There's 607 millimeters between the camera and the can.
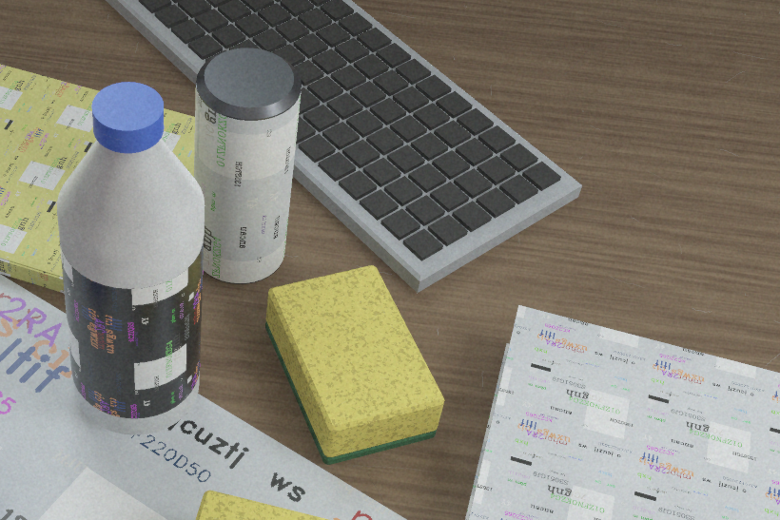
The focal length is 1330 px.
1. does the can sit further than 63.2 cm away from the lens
no
